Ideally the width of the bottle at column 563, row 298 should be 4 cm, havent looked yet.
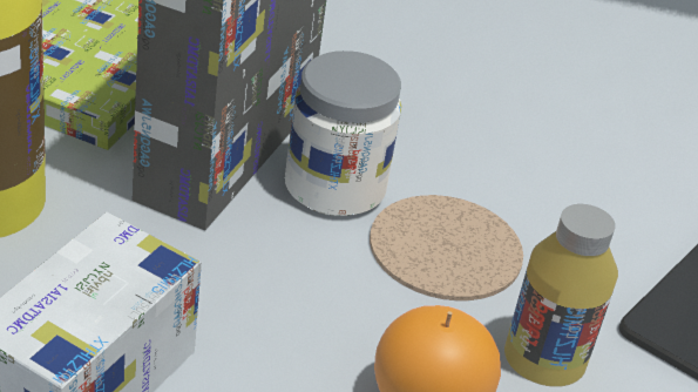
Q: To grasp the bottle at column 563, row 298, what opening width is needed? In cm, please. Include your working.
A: Distance ≈ 77.8 cm
Edge pixels: (523, 280), (607, 308)
Span in the image = √((607 − 523)² + (308 − 280)²) = 89 px
Focal length ≈ 1350 px
Actual span = distance × span in the image ÷ focal length = 77.8 × 89 ÷ 1350 = 5.1 cm
